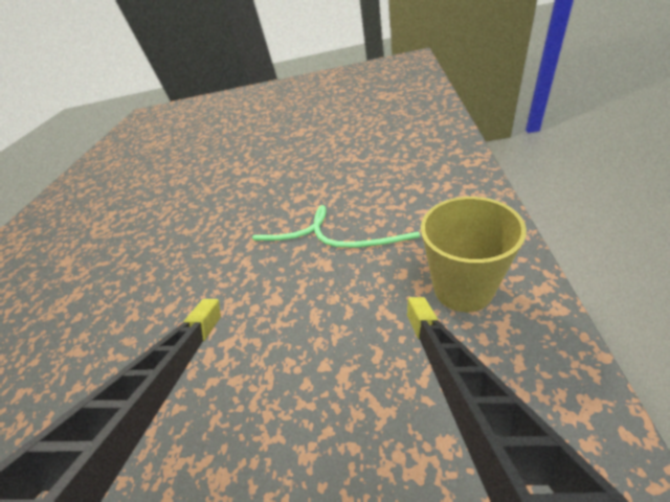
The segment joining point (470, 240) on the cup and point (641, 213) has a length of 166.8 centimeters.
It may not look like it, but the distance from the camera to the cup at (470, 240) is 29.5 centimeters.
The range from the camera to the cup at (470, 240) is 29.5 centimeters.
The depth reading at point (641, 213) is 142.5 centimeters.
